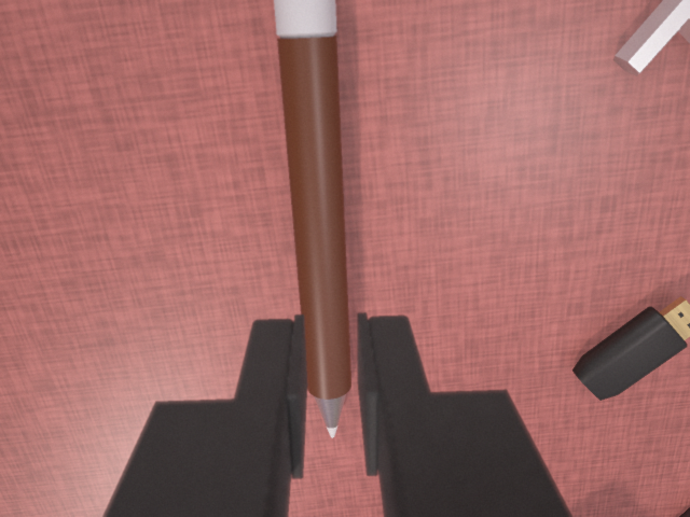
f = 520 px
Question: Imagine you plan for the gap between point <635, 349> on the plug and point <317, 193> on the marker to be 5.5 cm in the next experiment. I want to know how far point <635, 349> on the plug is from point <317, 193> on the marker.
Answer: Straight line: 12.2 cm.

